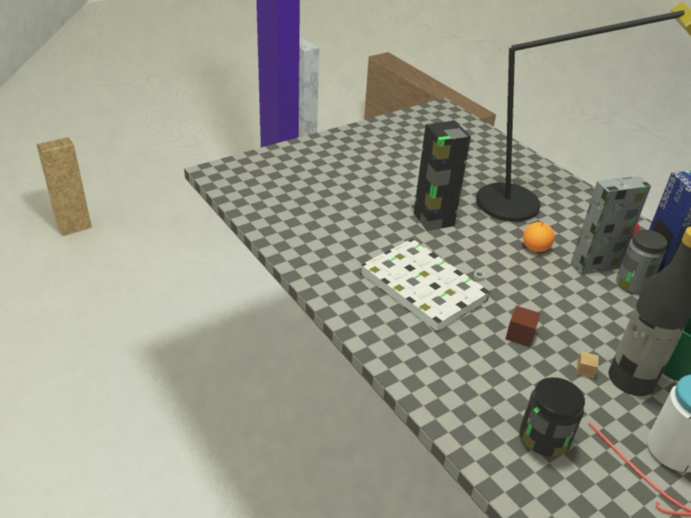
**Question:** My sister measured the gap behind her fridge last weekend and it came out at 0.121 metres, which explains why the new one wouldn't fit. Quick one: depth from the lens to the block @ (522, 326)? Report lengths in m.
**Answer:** 1.182 metres

